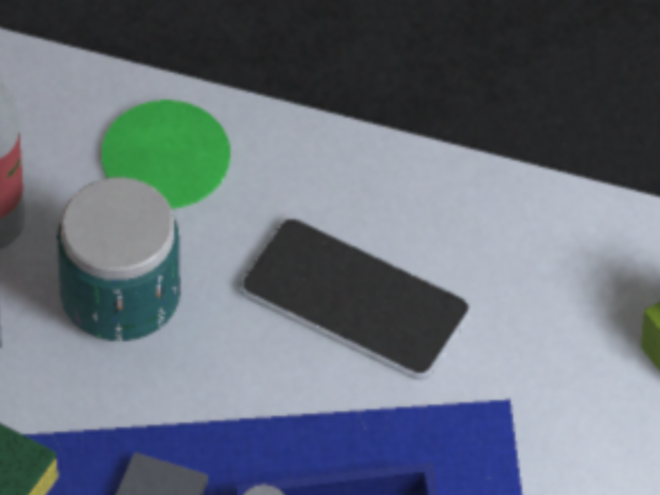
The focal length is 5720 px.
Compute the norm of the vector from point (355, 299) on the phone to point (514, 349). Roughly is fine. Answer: Around 12 cm.
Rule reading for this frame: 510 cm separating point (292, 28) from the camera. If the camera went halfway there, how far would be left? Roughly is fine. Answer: 255 cm.
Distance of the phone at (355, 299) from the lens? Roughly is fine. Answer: Around 419 cm.
